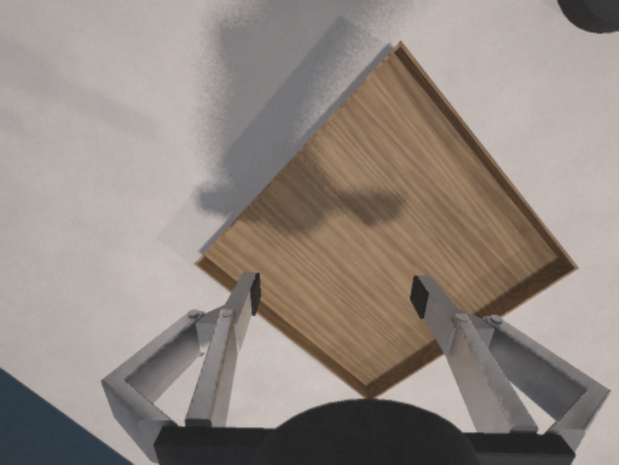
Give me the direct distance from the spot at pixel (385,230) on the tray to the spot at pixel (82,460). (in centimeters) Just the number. 221.6
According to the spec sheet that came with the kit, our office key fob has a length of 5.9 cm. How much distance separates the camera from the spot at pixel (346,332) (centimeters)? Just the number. 29.3
